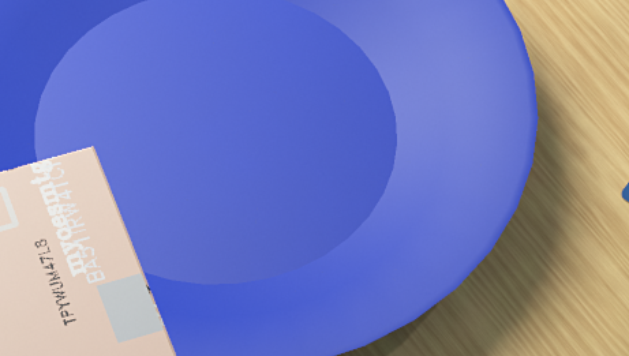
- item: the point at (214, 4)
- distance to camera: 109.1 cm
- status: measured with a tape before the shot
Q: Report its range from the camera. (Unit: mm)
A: 1091 millimetres.
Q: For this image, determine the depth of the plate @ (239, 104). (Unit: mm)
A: The depth is 1066 millimetres.
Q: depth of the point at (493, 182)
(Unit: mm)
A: Depth: 1030 millimetres.
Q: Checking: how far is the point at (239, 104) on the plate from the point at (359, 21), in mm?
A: I get 57 millimetres.
